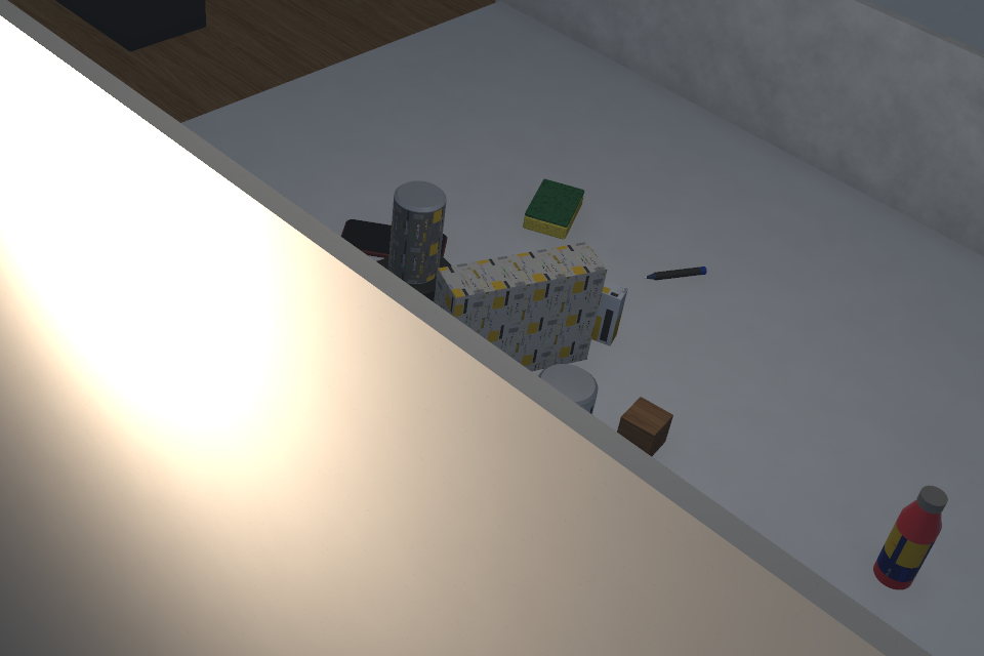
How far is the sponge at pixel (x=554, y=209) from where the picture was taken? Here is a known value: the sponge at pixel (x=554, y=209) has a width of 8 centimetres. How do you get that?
Real size = 8.0 cm (as stated)
Endpoints: (531, 202), (576, 215)
Apparent size = √((576 − 531)² + (215 − 202)²) = 47 px
Focal length ≈ 1220 px
Distance = focal length × real size ÷ apparent size = 1220 × 8.0 ÷ 47 = 207.7 cm
